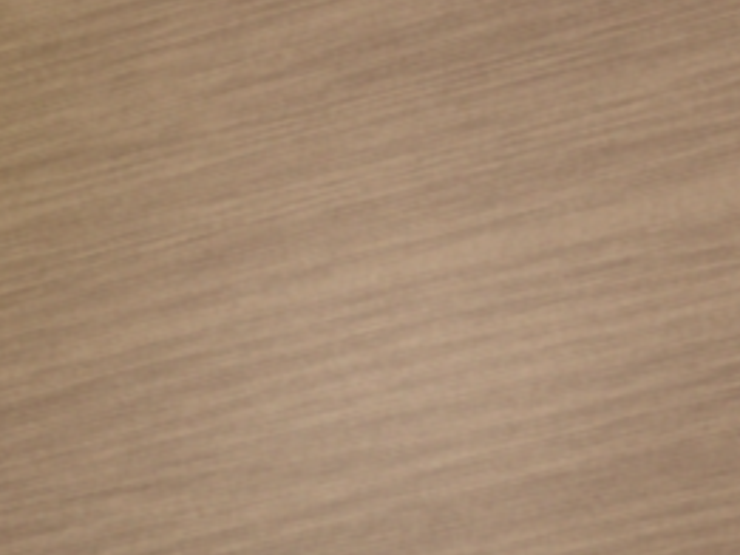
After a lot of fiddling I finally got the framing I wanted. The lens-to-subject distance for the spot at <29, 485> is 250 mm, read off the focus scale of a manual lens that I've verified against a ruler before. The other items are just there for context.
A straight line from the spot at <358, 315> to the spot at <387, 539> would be 42 mm long.
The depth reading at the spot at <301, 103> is 243 mm.
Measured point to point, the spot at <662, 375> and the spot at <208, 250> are 87 mm apart.
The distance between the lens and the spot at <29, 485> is 250 mm.
